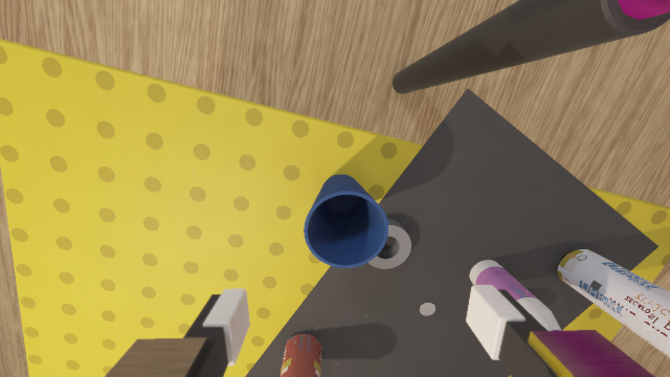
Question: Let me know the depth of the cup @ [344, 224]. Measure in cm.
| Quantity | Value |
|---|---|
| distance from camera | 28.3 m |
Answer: I think there's been a mix-up: it looks like 28.3 cm, not 28.3 m.

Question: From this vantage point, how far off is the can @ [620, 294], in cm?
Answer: around 26.8 cm

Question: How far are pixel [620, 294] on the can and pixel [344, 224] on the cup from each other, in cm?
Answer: around 30.3 cm

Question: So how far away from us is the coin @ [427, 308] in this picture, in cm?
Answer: around 35.7 cm

